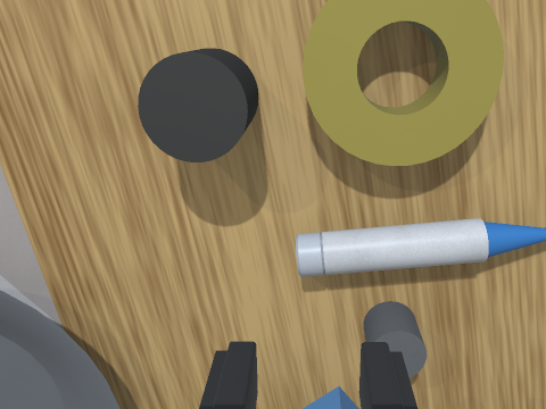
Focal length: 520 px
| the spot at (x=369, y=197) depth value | 21.5 cm. |
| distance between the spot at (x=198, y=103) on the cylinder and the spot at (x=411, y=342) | 12.5 cm. |
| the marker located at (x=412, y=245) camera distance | 20.2 cm. |
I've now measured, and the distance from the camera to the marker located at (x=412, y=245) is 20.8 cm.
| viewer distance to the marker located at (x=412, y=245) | 20.8 cm. |
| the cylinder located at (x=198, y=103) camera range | 17.5 cm. |
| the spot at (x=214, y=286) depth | 24 cm. |
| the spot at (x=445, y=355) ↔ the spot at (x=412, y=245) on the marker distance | 7 cm. |
